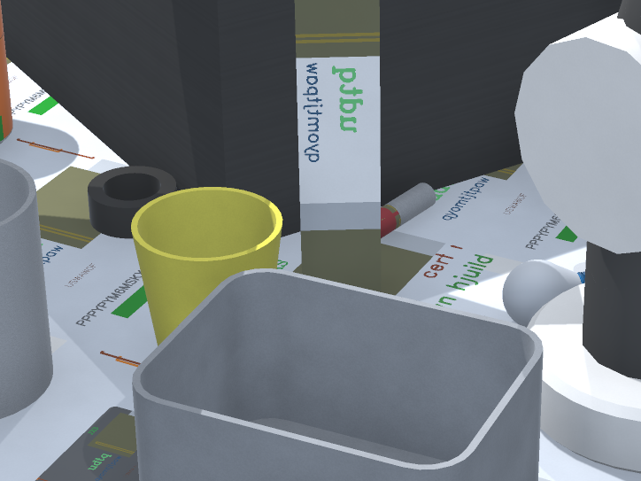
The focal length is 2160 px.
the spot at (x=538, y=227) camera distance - 118 cm
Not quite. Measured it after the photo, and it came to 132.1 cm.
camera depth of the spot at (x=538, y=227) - 132.1 cm
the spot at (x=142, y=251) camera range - 113.2 cm
